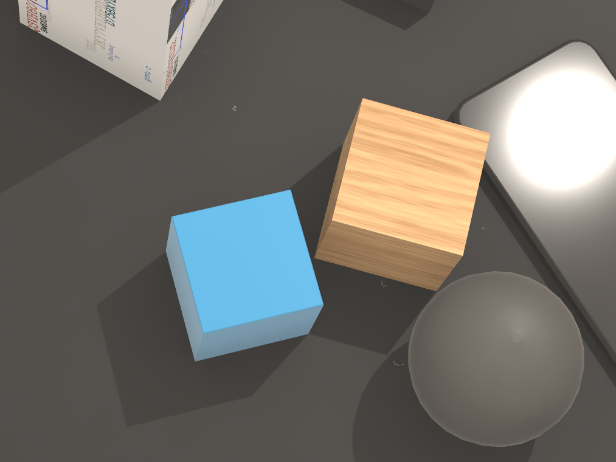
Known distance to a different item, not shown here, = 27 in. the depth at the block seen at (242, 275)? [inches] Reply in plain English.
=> Depth: 25.3 in.
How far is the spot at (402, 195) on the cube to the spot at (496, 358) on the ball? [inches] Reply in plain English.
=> Roughly 2.9 in.
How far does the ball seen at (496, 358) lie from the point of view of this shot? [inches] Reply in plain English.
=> Close to 24.6 in.
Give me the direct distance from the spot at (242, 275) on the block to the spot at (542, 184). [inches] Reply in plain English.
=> Roughly 5.6 in.
